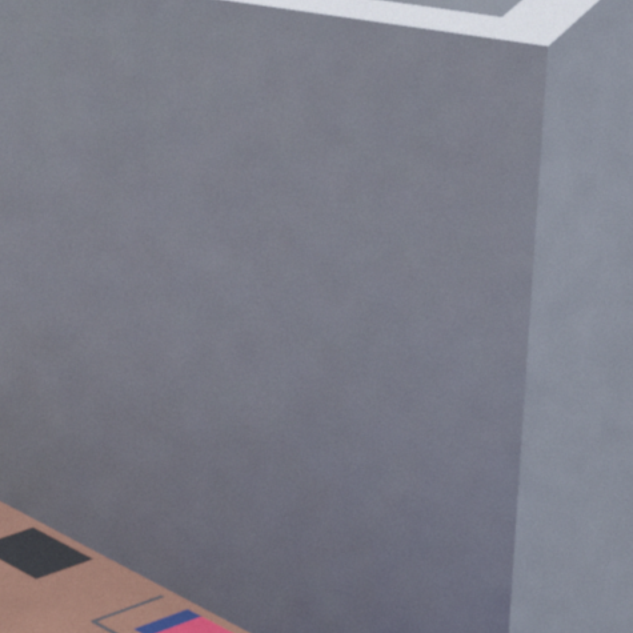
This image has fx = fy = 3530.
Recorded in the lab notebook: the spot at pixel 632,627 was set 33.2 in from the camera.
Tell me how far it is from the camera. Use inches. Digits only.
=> 33.2
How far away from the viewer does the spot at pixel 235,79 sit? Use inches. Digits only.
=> 28.1
